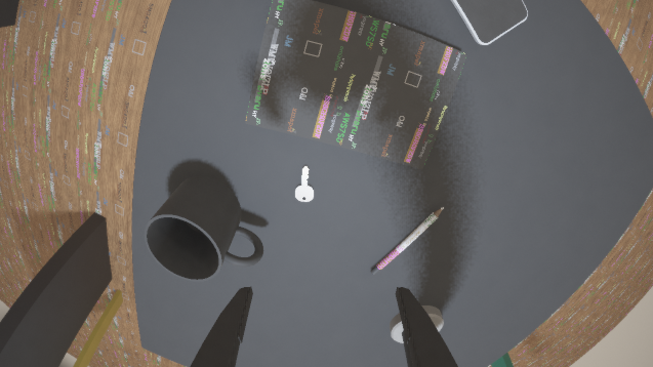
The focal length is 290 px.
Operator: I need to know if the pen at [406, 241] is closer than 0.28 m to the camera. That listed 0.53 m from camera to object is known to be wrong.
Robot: no
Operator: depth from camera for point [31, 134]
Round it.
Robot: 0.92 m
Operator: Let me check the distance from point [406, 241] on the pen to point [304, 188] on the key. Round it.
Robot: 0.14 m
